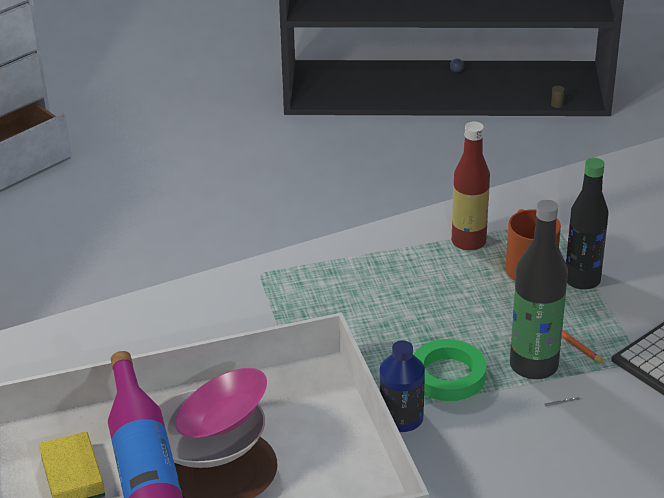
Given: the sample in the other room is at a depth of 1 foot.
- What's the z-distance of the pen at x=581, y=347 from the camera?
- About 7.8 feet
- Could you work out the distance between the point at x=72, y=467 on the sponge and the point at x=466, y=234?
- About 2.6 feet
